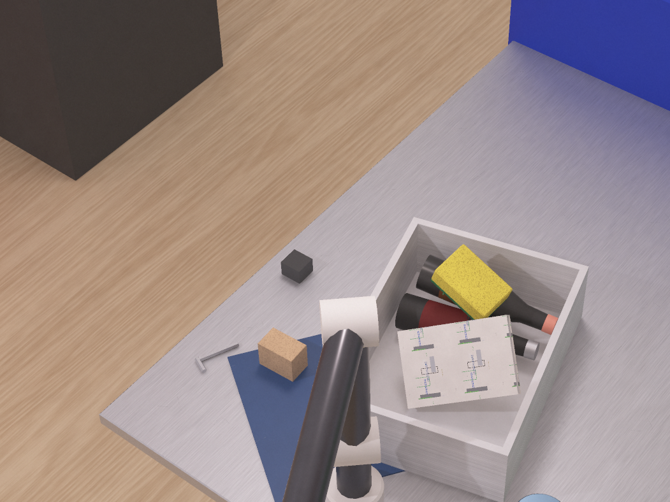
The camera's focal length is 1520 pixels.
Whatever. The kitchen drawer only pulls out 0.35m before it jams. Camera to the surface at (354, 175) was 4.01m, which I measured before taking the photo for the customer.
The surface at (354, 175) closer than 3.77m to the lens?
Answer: no
